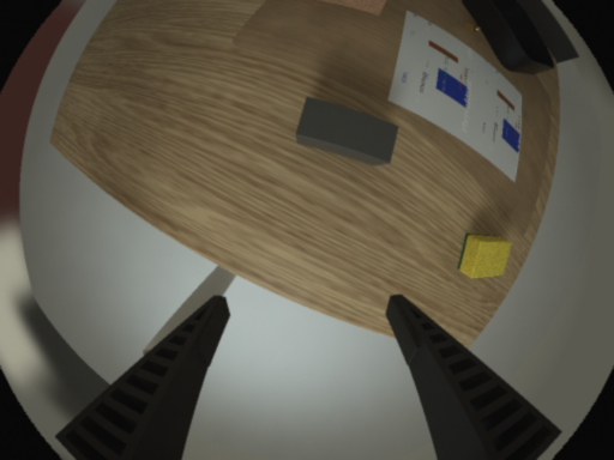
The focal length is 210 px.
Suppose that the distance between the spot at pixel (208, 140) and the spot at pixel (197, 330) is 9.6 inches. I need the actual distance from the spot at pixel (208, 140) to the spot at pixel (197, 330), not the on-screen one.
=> 9.6 inches
